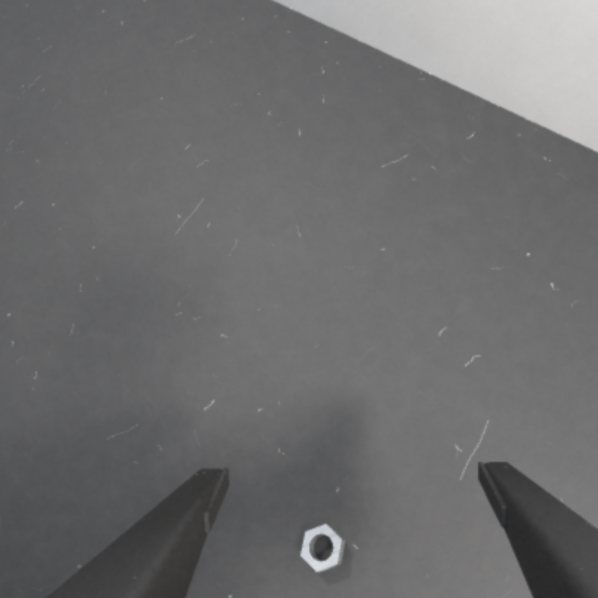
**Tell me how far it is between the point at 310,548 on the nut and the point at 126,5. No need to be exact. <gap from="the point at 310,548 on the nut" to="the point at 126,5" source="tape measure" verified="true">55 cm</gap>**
It's 55 cm, as stated.

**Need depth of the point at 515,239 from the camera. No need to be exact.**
34 cm.

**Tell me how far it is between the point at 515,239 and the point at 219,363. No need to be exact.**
21 cm

